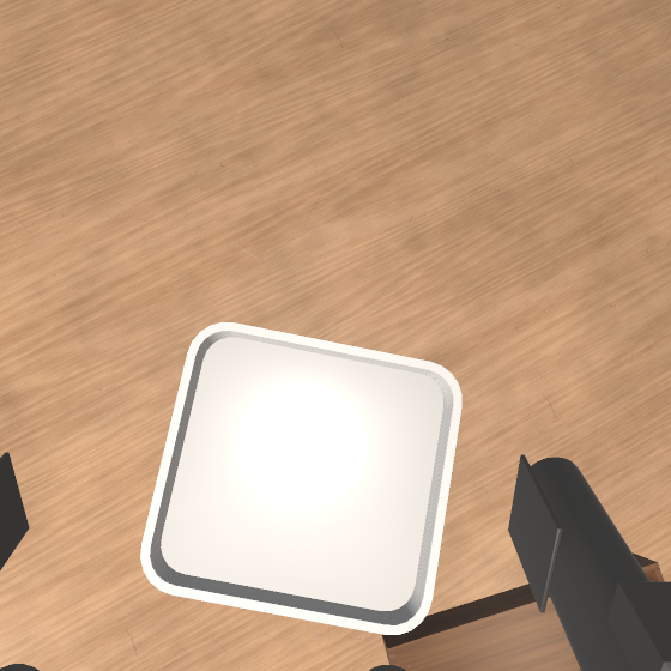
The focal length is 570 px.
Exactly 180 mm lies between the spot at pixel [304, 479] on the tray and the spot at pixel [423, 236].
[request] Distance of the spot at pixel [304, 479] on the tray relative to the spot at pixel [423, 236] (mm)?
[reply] 180 mm.
